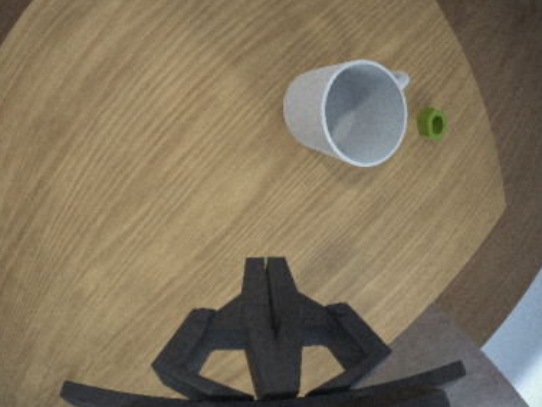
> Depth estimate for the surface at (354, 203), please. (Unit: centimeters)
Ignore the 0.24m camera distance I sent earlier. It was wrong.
Approximately 32.2 cm.
